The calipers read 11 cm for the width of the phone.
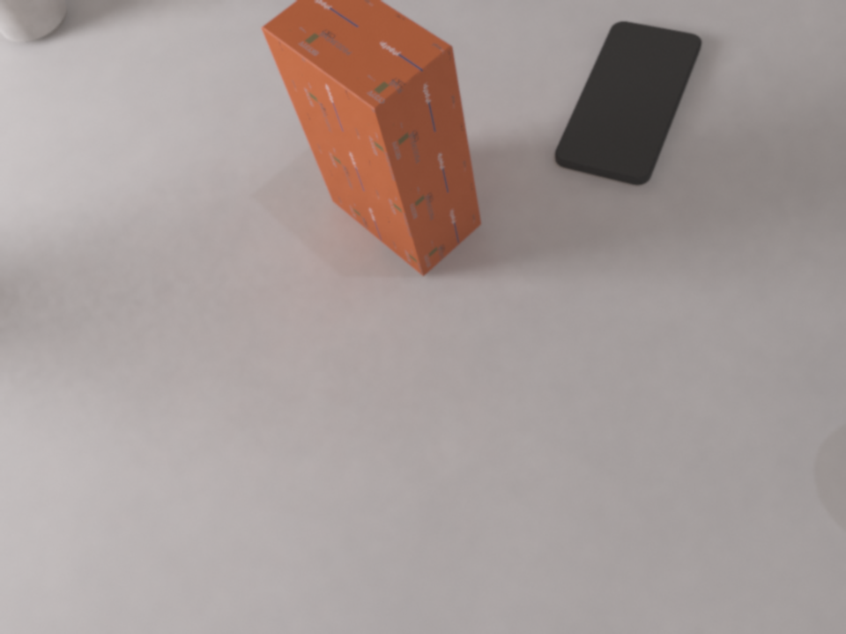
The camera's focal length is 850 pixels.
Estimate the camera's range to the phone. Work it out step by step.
Actual size: about 11.0 cm (your figure)
Edge pixels: (585, 83), (673, 118)
Size in pixels = sqrt((673 - 585)^2 + (118 - 83)^2) = 95 px
Distance = focal length * actual size / size in pixels = 850 * 11.0 / 95 = 98.4 cm
